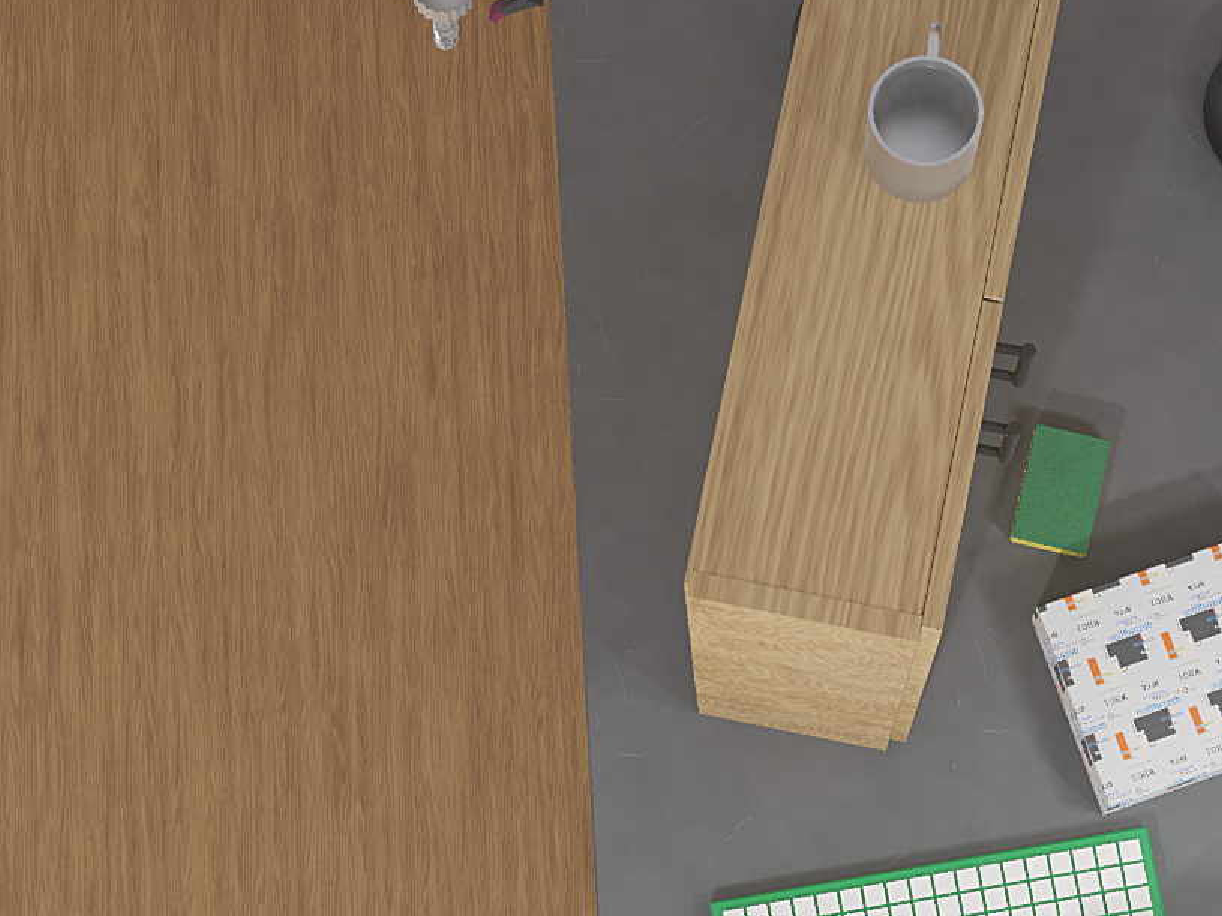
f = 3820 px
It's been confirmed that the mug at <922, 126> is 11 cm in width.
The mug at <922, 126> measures 11 cm across.
